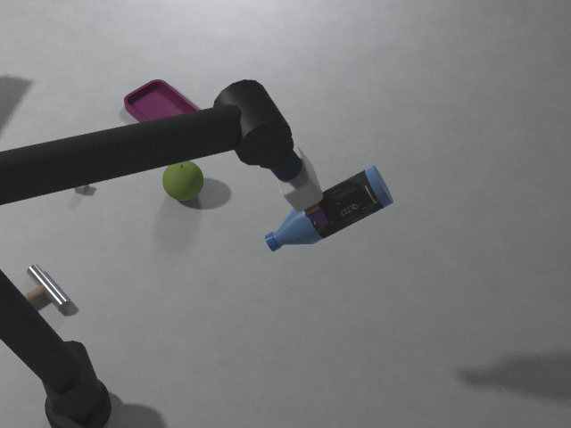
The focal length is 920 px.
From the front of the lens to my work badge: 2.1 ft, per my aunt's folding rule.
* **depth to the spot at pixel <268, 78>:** 7 ft
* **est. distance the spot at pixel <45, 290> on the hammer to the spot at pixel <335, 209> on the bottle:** 2 ft
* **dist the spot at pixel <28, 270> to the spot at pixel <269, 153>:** 2.2 ft
